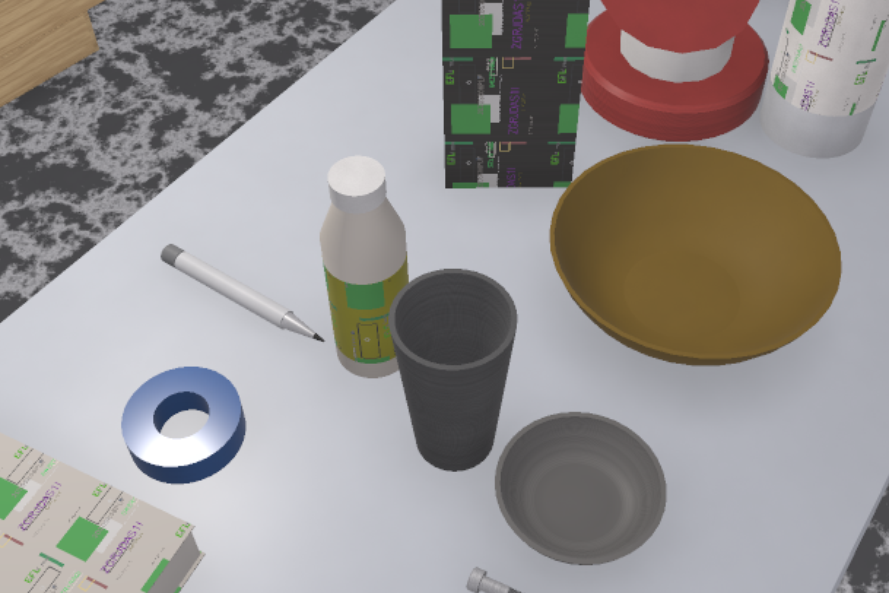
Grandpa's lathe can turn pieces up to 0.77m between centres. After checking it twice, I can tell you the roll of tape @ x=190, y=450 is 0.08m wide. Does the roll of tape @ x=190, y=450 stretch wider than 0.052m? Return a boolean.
true
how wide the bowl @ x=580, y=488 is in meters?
0.11m
